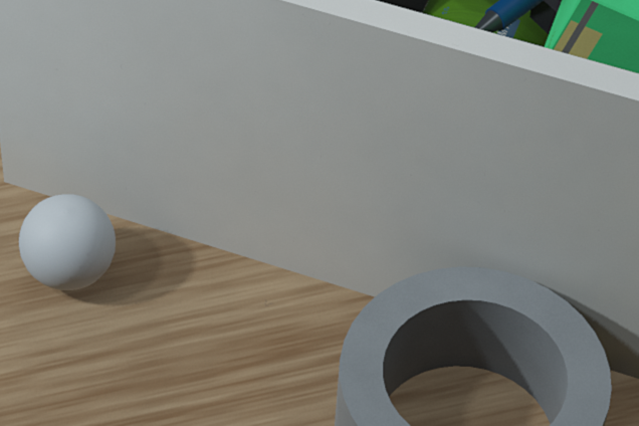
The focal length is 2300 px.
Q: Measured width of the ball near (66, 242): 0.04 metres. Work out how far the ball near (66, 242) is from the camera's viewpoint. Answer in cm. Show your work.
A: Physical size = 4.0 cm (as stated)
Edge pixels: (19, 242), (115, 242)
Apparent size = 115 − 19 = 96 px
Distance = focal length × physical size ÷ apparent size = 2300 × 4.0 ÷ 96 = 95.8 cm
